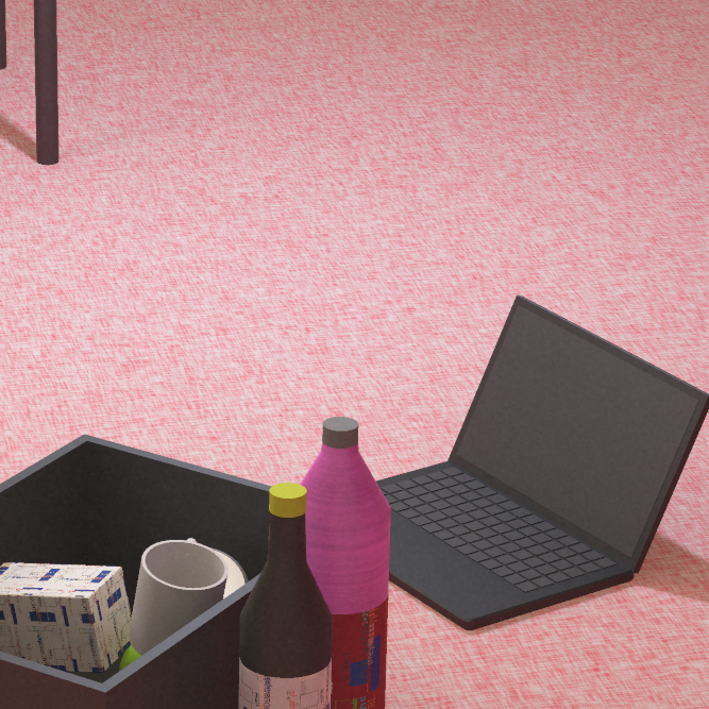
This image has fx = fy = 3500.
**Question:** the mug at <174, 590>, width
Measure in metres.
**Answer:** 0.09 metres

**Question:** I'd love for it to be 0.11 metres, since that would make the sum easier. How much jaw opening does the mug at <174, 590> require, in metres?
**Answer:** 0.09 metres

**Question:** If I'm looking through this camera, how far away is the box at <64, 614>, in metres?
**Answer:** 3.03 metres

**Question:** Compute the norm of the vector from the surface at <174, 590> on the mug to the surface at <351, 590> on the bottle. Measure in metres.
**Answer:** 0.15 metres

